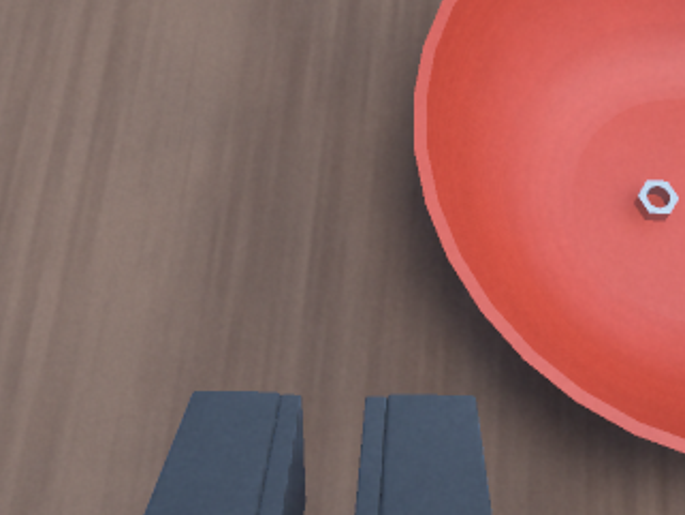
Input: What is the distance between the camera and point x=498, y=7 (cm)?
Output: About 31.9 centimeters.
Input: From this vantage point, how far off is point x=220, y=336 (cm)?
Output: Its depth is about 31.4 centimeters.
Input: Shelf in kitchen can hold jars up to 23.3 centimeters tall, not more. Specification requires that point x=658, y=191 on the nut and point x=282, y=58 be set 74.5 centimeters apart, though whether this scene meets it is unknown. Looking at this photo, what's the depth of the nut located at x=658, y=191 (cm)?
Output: About 32.8 centimeters.
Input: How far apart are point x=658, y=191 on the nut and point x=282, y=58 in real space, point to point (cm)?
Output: ~11 centimeters
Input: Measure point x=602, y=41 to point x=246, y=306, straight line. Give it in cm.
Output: Straight line: 12.3 centimeters.
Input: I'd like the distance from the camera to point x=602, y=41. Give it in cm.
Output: Close to 34 centimeters.
